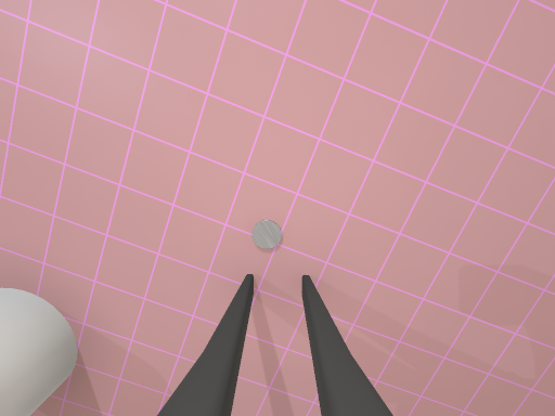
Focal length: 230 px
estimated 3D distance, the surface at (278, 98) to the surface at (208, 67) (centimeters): 4.2
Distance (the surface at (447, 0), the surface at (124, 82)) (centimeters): 17.9
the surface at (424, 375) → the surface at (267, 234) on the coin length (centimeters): 15
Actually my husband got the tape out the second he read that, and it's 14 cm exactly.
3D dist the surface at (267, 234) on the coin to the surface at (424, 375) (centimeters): 14
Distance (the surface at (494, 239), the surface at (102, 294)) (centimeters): 23.8
